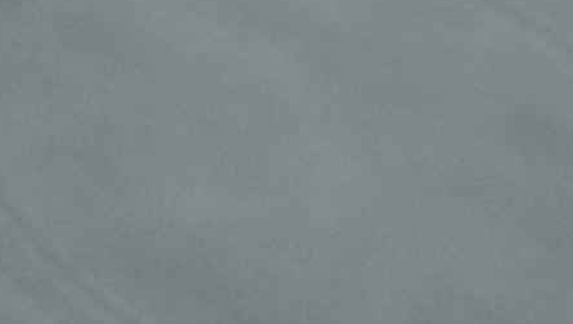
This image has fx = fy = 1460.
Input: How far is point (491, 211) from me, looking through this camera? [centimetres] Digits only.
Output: 24.2
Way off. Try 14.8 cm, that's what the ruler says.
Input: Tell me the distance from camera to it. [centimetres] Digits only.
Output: 14.8
